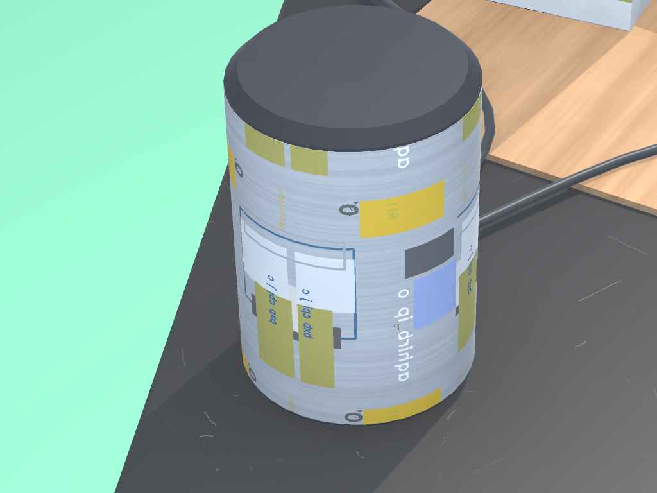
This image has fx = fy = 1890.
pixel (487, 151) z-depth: 68.4 centimetres.
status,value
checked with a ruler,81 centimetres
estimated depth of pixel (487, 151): 81 centimetres.
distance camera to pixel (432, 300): 65.3 centimetres.
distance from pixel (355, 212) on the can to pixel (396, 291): 3.8 centimetres.
